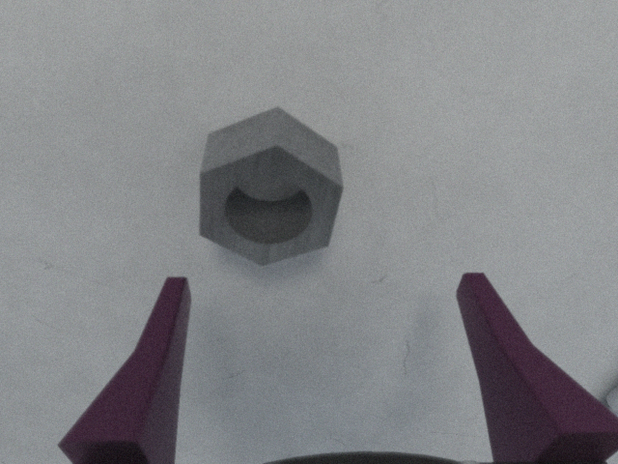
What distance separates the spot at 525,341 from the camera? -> The depth is 10 cm.
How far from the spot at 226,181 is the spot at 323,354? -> 10 cm or so.
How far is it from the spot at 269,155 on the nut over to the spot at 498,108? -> Close to 5.7 cm.
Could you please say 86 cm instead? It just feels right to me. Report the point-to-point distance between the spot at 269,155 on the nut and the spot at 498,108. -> roughly 5.7 cm
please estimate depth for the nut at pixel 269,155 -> About 10.1 cm from the camera.
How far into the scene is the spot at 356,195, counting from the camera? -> It's about 13.2 cm away.
